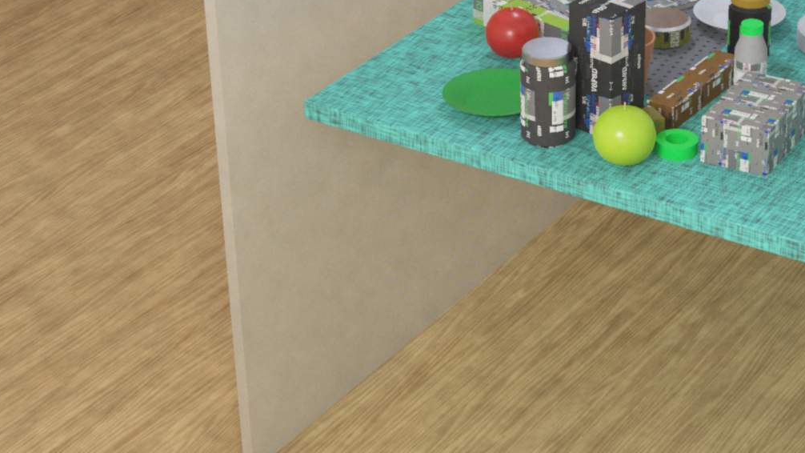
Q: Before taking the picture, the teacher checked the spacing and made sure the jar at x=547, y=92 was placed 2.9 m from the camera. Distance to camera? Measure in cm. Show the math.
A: Distance = 290.0 cm (your figure)
There's nothing to calculate: the depth is 290.0 cm.
